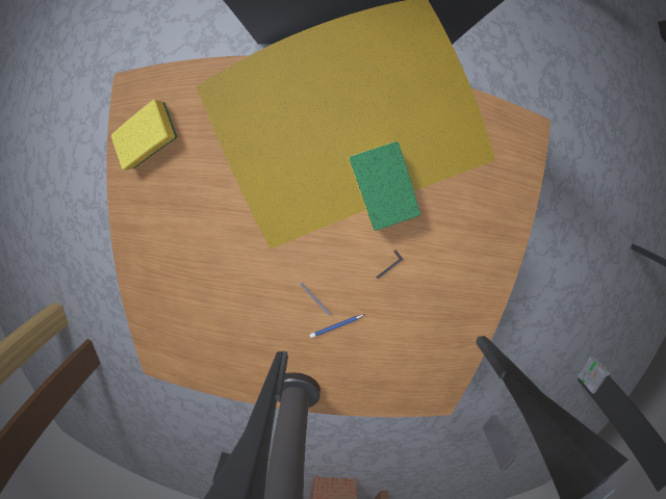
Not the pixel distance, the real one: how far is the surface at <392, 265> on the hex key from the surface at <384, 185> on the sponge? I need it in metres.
0.125

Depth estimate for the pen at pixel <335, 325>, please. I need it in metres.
0.427

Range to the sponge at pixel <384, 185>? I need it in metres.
0.324

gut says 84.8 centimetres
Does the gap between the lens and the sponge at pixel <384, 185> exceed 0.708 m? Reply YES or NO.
NO

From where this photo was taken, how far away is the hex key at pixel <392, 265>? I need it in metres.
0.394

